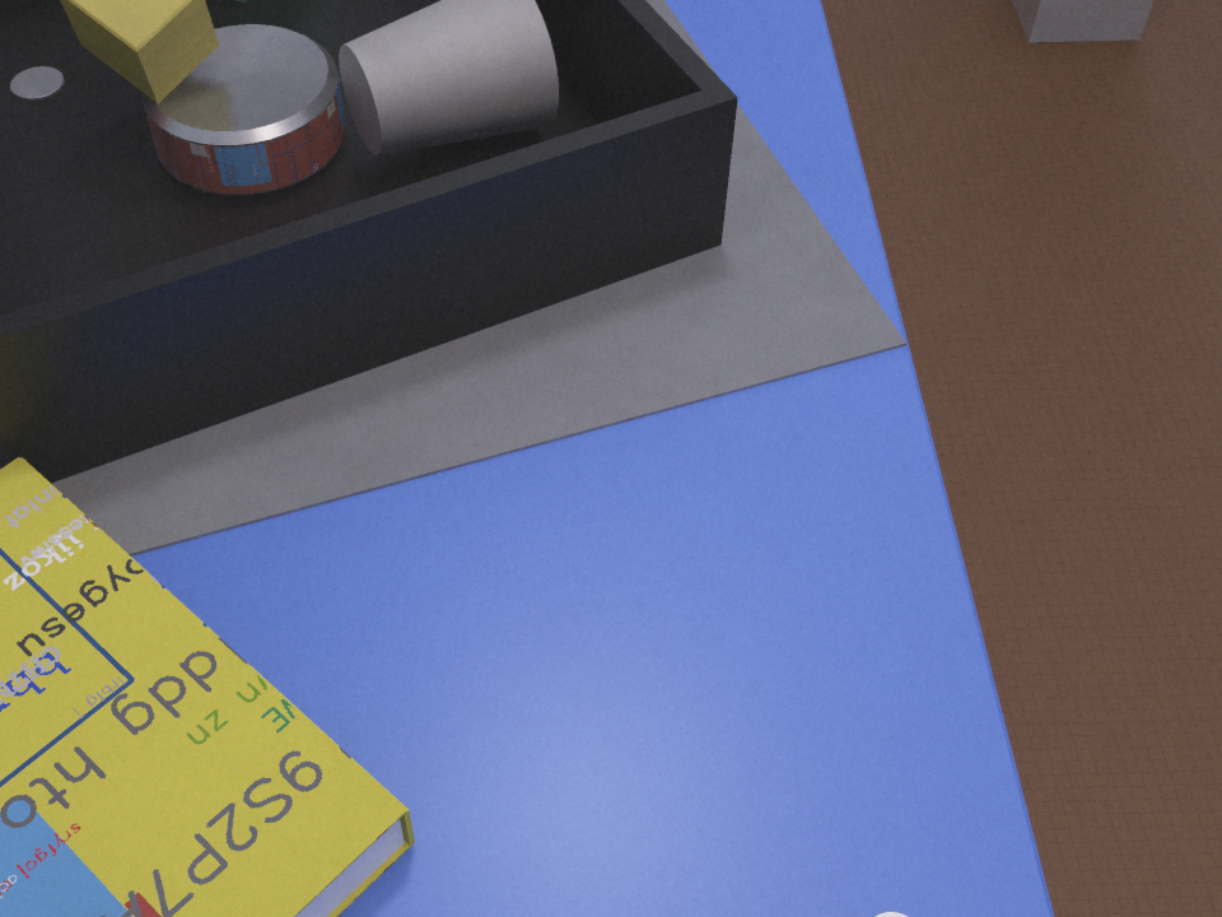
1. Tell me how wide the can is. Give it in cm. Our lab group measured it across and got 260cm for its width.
260cm can't be right. It looks like about 8.2cm.
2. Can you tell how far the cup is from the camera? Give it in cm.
approximately 59.8cm
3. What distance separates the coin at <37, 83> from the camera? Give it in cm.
approximately 67.9cm
